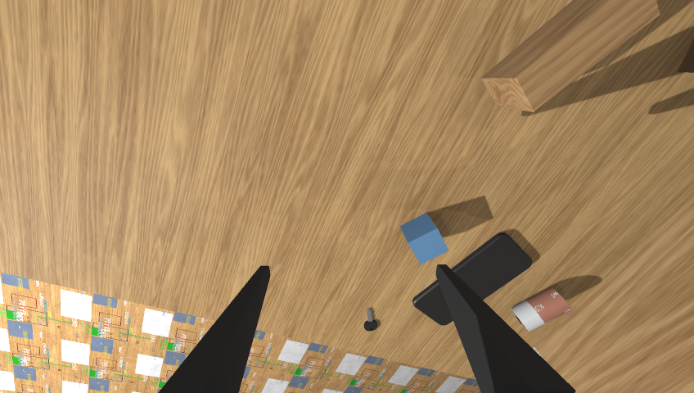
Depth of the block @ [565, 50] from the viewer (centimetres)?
roughly 18.9 cm

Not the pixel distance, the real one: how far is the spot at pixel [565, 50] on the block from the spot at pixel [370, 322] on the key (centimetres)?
roughly 35.9 cm

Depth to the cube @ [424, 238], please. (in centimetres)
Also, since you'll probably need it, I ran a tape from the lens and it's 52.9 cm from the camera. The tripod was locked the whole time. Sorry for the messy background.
52.9 cm

